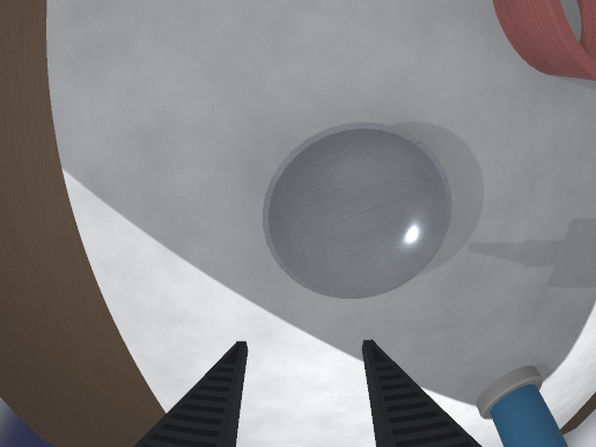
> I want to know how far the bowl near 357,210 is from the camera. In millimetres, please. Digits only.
173
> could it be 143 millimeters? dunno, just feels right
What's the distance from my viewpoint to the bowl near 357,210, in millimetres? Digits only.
173
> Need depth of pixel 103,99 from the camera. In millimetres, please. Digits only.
147
